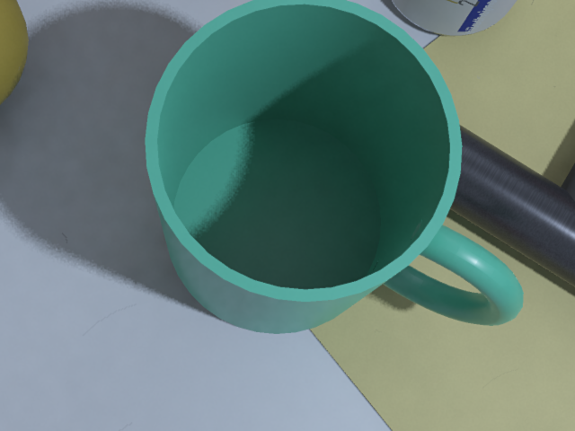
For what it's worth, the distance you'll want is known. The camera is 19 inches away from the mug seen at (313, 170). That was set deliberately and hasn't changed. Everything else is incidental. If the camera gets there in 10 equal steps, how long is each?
1.9 inches.

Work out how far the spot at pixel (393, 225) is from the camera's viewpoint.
17.5 inches.

